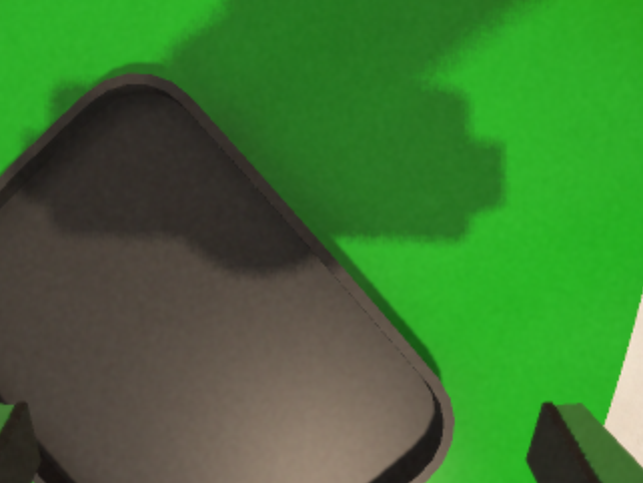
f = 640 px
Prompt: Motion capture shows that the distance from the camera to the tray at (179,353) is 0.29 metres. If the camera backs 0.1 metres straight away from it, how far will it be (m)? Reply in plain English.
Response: It works out to 0.39 metres.

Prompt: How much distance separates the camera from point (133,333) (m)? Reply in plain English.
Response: Seen from the camera, point (133,333) lies at a depth of 0.289 metres.

